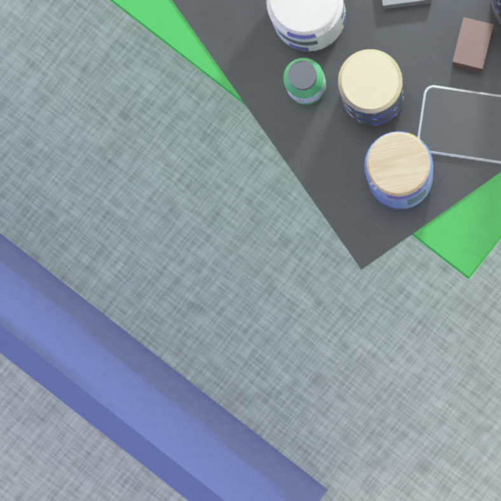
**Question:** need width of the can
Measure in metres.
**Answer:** 0.06 m.

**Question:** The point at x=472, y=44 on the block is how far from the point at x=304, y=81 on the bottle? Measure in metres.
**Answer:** 0.19 m.

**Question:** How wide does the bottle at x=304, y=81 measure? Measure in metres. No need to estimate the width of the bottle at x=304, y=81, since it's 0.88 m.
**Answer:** 0.88 m can't be right. It looks like about 0.04 m.

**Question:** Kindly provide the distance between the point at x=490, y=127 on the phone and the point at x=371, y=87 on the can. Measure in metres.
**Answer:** 0.17 m.

